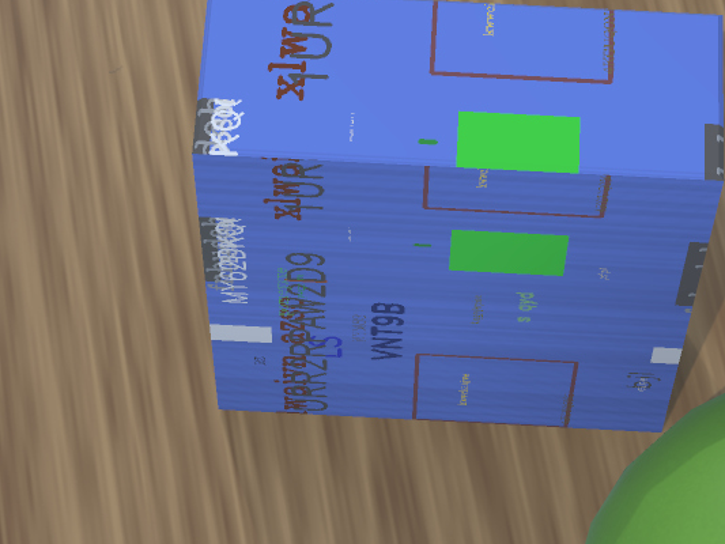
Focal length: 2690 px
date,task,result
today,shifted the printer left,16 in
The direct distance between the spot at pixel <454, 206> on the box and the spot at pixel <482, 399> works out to 3 in.
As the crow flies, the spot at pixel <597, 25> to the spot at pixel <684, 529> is 3 in.
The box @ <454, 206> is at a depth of 15 in.
